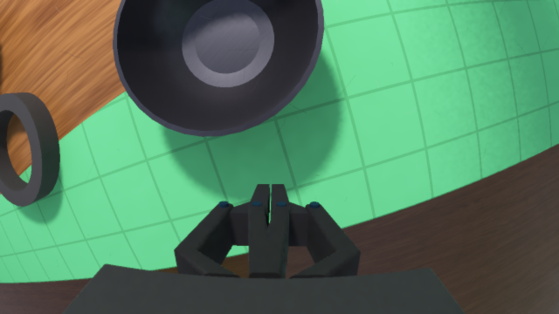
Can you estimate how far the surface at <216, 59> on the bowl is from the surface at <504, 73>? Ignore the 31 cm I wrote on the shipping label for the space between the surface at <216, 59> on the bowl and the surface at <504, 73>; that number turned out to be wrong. In the real scene, the surface at <216, 59> on the bowl and the surface at <504, 73> are separated by 22.7 cm, point to point.
